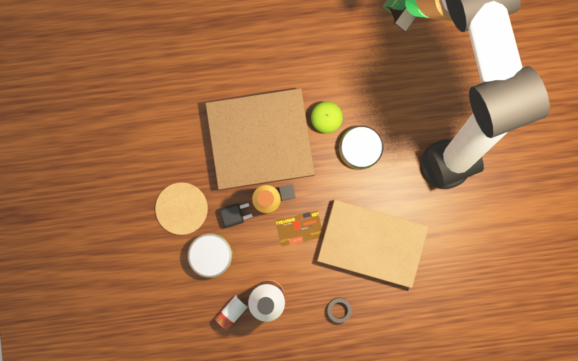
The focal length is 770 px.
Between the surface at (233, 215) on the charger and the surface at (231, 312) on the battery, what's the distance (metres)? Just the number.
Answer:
0.2
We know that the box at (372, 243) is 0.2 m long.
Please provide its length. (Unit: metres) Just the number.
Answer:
0.2
